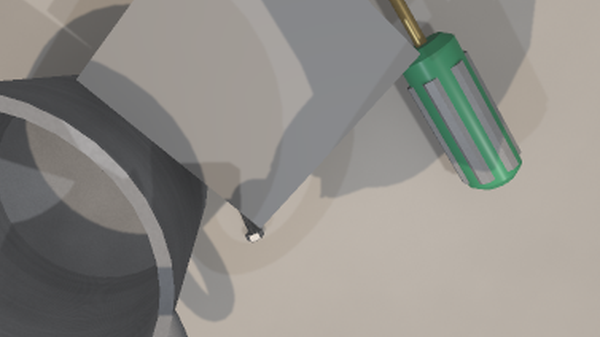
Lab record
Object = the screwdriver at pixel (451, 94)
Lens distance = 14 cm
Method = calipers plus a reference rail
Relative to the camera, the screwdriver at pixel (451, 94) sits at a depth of 14 cm.
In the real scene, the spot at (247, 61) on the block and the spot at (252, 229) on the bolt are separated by 7.2 cm, point to point.
